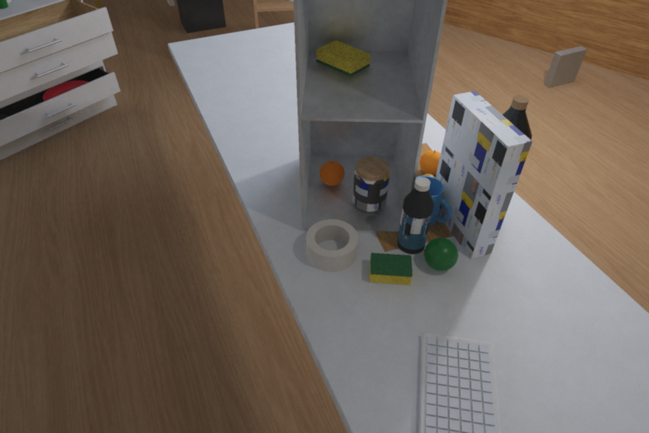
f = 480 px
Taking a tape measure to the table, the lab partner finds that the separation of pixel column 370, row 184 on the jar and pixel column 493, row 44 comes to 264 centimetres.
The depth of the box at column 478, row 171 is 96 centimetres.
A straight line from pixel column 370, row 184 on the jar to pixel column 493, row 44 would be 264 centimetres long.
